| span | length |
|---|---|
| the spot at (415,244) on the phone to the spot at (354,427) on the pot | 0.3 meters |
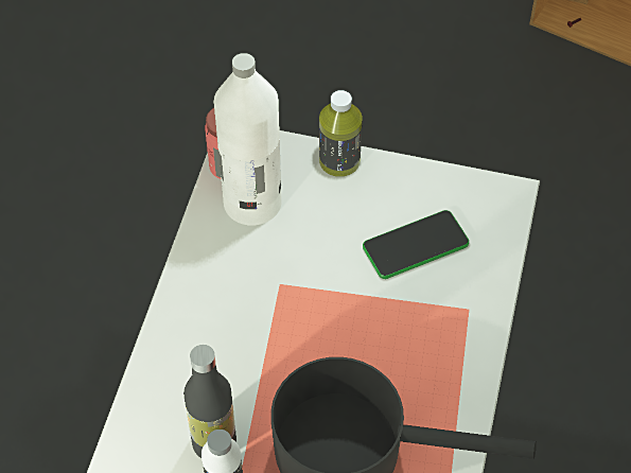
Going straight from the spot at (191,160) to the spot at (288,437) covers 1.4 meters.
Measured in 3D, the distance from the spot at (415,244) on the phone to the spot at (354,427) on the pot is 0.3 meters.
